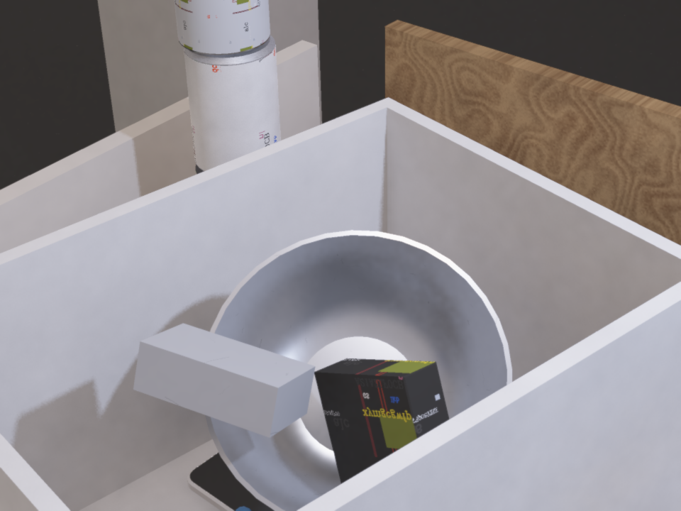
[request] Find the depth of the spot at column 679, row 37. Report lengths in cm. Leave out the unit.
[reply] 332.1
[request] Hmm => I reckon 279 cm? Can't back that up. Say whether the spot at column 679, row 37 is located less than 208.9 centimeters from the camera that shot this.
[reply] No.
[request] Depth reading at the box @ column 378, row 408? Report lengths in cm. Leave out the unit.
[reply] 73.6
